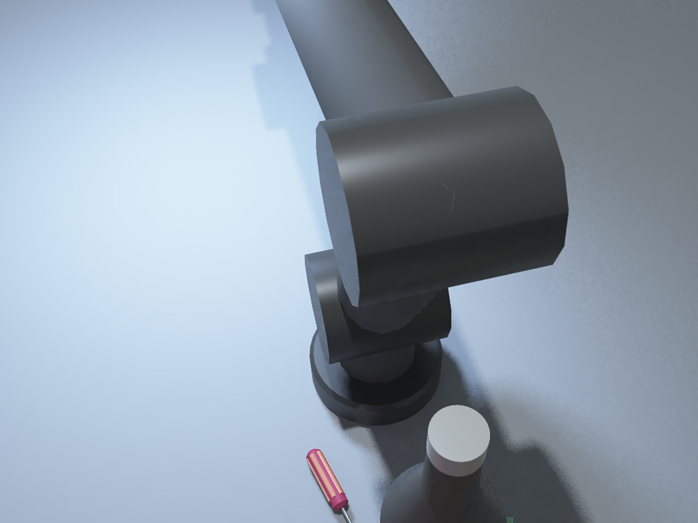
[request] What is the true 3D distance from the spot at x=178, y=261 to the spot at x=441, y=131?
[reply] ~533 millimeters
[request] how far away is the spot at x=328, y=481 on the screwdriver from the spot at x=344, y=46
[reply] ~375 millimeters
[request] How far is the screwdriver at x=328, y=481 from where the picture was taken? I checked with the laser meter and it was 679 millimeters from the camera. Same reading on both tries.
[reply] 679 millimeters
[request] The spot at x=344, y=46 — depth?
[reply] ~468 millimeters
